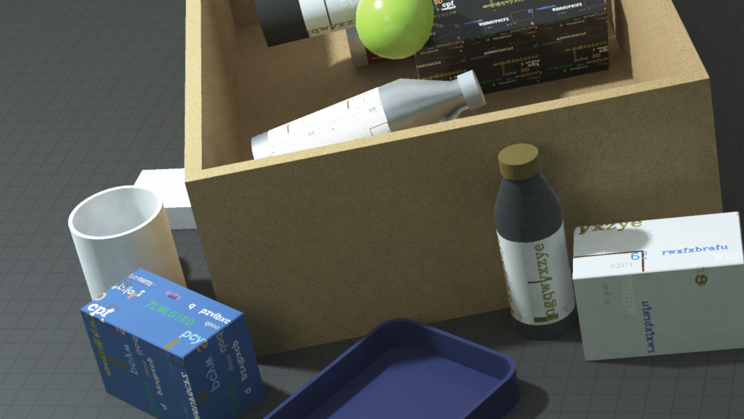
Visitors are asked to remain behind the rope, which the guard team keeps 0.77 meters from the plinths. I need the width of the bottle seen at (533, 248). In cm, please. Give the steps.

Distance: about 144.3 cm
Edge pixels: (500, 247), (565, 236)
Span in pixels = sqrt((565 - 500)^2 + (247 - 236)^2) = 66 px
Focal length: about 1920 px
Physical span = distance * span in pixels / focal length = 144.3 * 66 / 1920 = 5.0 cm
